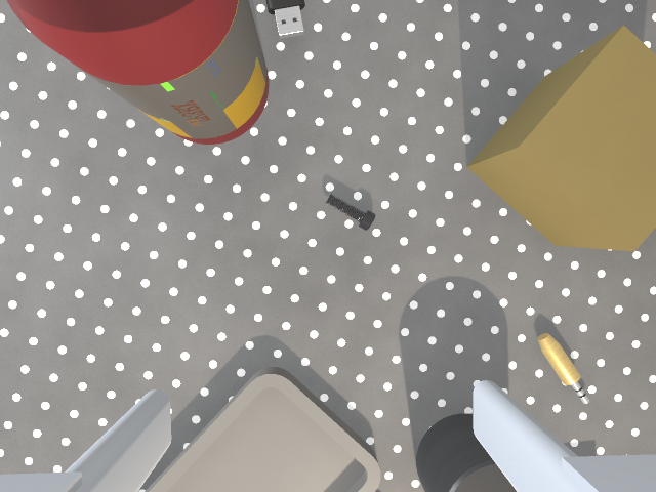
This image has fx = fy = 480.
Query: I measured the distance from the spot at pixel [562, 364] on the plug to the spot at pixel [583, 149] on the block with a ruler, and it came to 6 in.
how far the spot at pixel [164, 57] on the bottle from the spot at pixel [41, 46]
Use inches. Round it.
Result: 8 in.
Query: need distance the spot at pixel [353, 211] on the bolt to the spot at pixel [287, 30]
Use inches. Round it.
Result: 5 in.
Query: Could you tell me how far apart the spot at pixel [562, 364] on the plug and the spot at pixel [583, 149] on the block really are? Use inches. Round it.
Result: 6 in.
